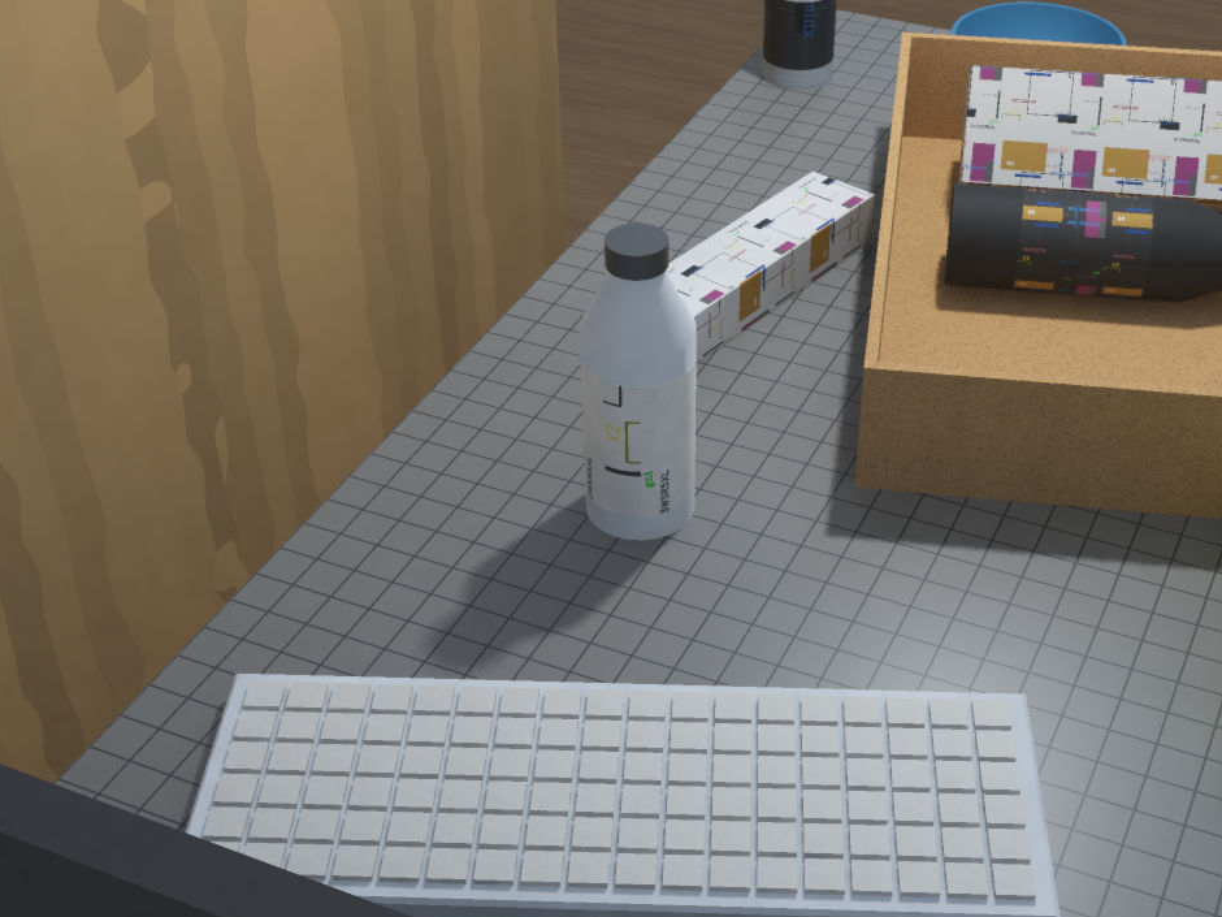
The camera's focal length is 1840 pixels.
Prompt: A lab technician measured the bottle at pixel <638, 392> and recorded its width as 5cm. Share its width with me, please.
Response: 5cm.

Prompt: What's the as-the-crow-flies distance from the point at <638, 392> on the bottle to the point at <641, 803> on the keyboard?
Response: 19cm.

